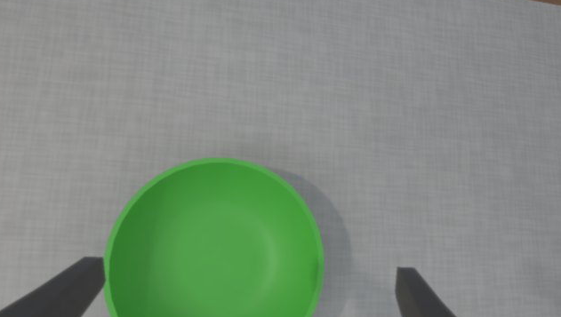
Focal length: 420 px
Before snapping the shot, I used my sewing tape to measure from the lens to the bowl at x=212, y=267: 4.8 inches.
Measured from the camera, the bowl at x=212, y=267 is 4.8 inches away.
